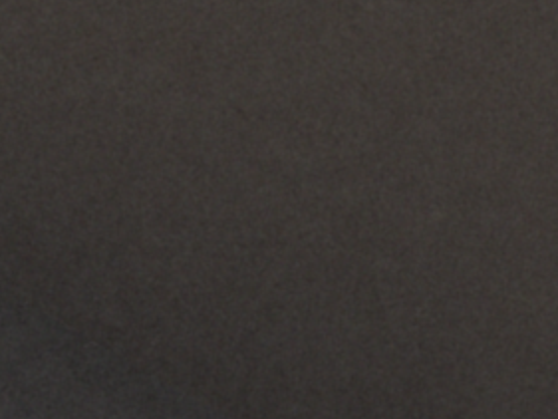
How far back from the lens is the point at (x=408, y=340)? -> 0.378 m, roughly.
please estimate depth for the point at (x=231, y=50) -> 0.386 m, roughly.
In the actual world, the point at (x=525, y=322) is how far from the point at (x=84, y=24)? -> Close to 0.119 m.
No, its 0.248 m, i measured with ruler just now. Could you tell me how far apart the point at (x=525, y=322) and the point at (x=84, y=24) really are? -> Straight line: 0.248 m.
